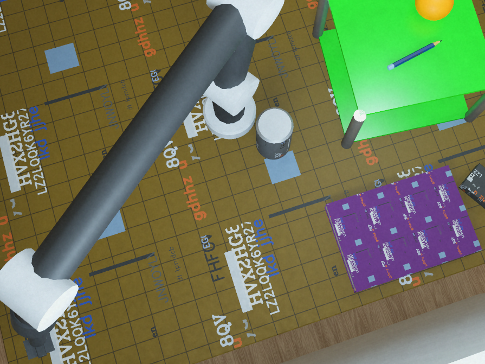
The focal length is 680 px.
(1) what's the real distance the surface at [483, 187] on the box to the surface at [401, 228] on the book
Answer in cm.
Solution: approximately 17.6 cm
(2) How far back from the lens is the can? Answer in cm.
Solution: approximately 117.8 cm
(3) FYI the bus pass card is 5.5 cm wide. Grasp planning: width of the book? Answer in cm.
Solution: approximately 16.6 cm
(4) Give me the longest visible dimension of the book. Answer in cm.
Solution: approximately 24.6 cm
